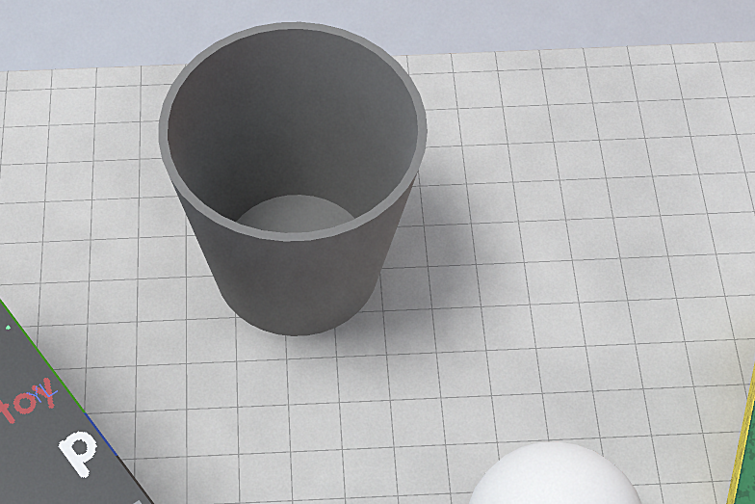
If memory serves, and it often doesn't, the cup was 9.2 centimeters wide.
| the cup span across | 8.3 centimeters |
